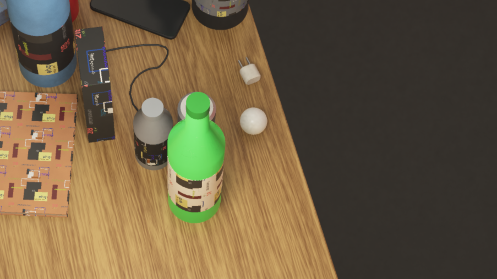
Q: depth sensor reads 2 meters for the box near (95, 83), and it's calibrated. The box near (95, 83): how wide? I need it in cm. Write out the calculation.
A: Depth = 200.0 cm (as stated)
Edge pixels: (81, 86), (110, 82)
Apparent size = √((110 − 81)² + (86 − 82)²) = 29 px
Focal length ≈ 1320 px
True size = depth × apparent size ÷ focal length = 200.0 × 29 ÷ 1320 = 4.4 cm
